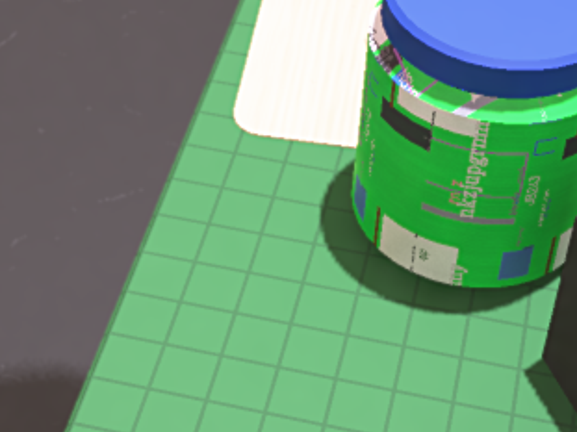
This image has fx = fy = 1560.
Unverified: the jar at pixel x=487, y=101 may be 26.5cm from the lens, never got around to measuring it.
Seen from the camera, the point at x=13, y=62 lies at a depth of 177.6cm.
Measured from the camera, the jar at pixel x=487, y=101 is 46.7cm away.
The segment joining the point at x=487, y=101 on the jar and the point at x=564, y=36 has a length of 3cm.
